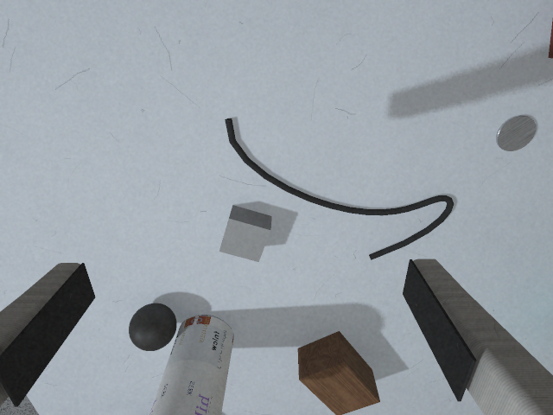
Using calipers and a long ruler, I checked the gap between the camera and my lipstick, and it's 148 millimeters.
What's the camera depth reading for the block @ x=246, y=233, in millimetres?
About 238 millimeters.
